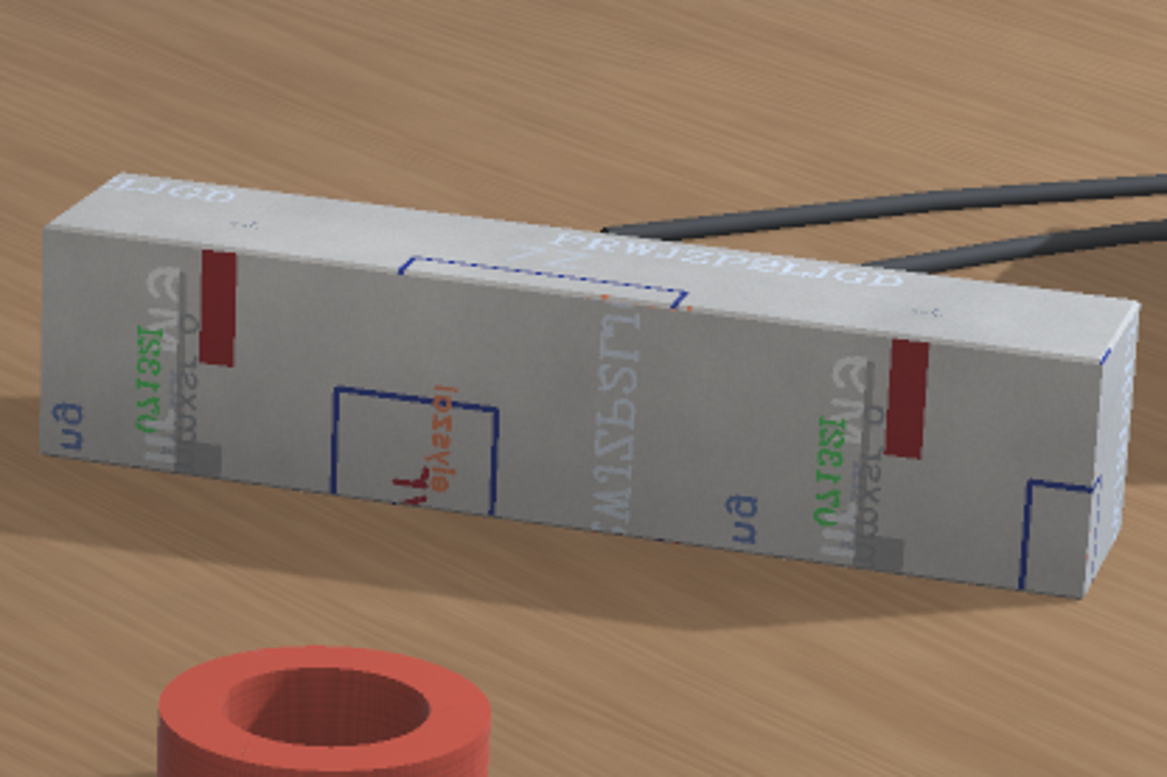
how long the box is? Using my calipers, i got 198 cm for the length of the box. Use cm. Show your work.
198 cm can't be right, so I'll go by the picture.
Depth ≈ 89.8 cm
Endpoints: (43, 314), (1126, 452)
Size in pixels = √((1126 − 43)² + (452 − 314)²) = 1092 px
Focal length ≈ 4990 px
True size = depth × size in pixels ÷ focal length = 89.8 × 1092 ÷ 4990 = 19.7 cm
